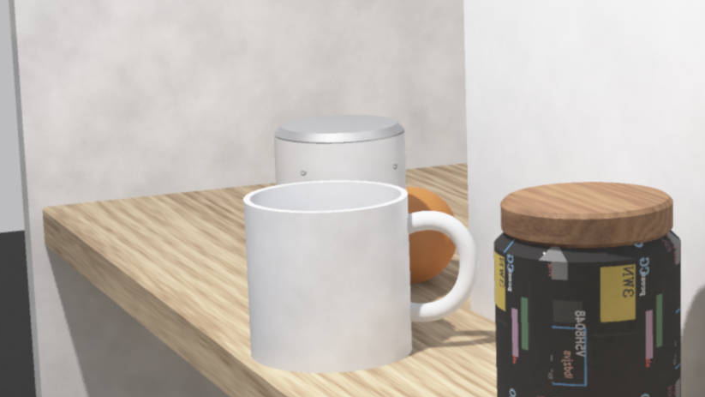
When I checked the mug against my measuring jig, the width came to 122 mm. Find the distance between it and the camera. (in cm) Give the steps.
Physical span ≈ 12.2 cm (your figure)
Endpoints: (248, 280), (477, 270)
Apparent span = sqrt((477 - 248)^2 + (280 - 270)^2) = 229 px
Focal length ≈ 2160 px
Depth = focal length * physical span / apparent span = 2160 * 12.2 / 229 = 115.1 cm
